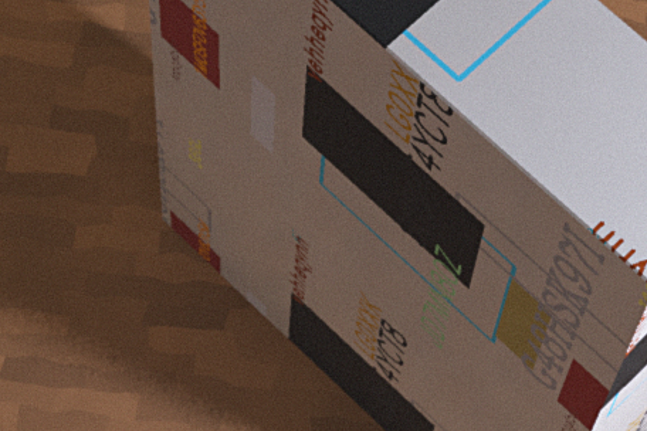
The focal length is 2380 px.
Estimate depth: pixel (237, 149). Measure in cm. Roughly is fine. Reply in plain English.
About 86 cm.
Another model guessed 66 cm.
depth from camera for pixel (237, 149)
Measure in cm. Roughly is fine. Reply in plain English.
Estimated at 86 cm.
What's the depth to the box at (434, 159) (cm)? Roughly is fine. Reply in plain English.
73 cm.
